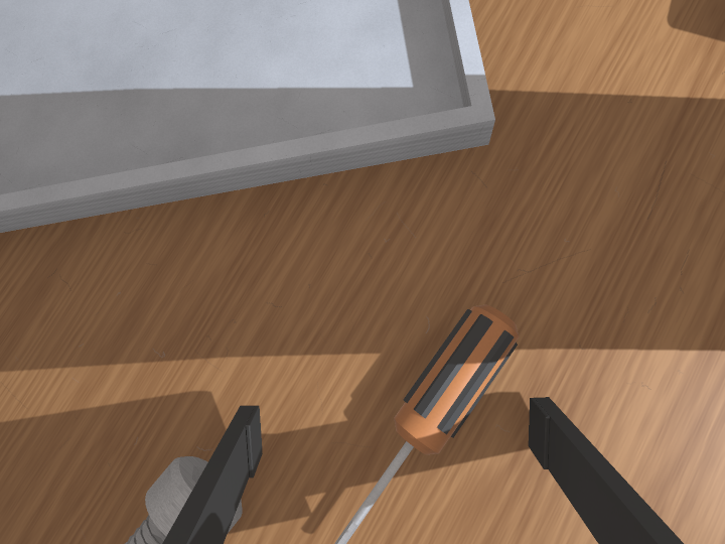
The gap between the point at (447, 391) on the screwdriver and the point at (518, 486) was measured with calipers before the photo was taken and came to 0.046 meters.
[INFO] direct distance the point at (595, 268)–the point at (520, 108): 0.075 meters.
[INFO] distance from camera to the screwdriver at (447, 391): 0.162 meters.
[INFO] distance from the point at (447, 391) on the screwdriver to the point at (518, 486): 0.046 meters.
